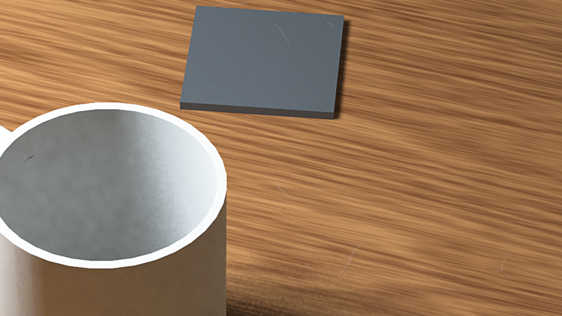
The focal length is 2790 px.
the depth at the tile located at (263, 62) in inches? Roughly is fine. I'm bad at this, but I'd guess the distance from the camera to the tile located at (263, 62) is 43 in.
42 in.
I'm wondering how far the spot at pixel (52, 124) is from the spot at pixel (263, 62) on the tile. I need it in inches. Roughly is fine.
6 in.
